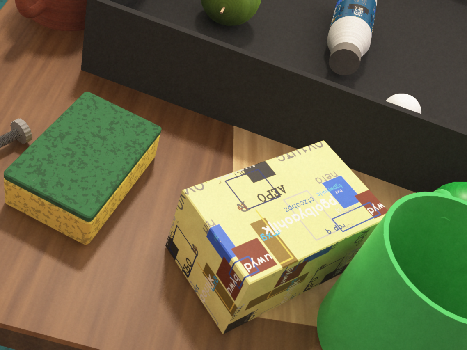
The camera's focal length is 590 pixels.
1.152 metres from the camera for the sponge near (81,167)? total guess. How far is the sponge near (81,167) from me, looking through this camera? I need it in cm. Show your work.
Physical size ~ 7.4 cm
Edges: (41, 133), (124, 196)
Size in pixels = sqrt((124 - 41)**2 + (196 - 133)**2) = 104 px
Depth = focal length * physical size / size in pixels = 590 * 7.4 / 104 = 42.0 cm
